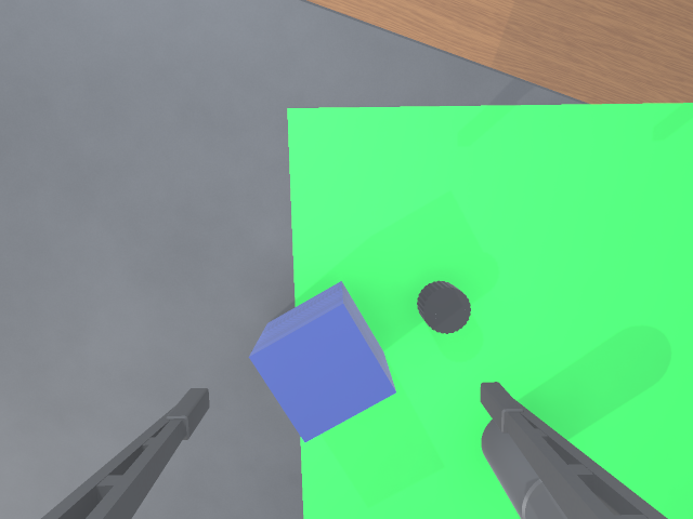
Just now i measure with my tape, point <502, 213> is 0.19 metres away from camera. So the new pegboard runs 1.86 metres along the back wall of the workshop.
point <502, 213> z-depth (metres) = 0.19
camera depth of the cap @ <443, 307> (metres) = 0.18
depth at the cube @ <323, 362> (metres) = 0.15
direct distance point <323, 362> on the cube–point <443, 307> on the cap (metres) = 0.06
